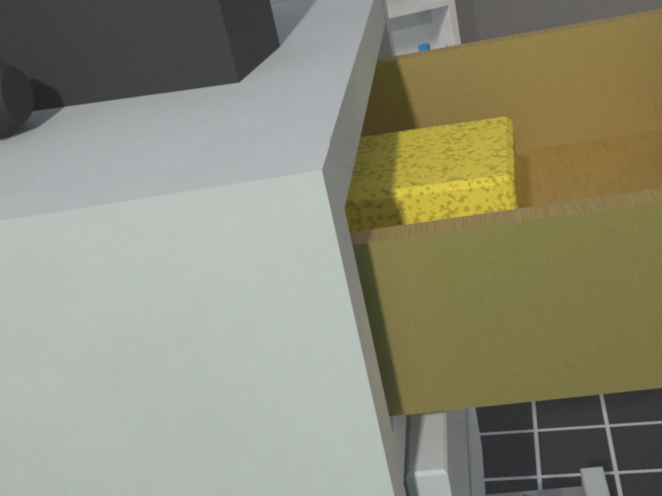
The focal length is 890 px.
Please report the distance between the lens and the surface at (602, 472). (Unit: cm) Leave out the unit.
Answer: 48.2
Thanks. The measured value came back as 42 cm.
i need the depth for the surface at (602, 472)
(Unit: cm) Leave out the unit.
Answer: 42
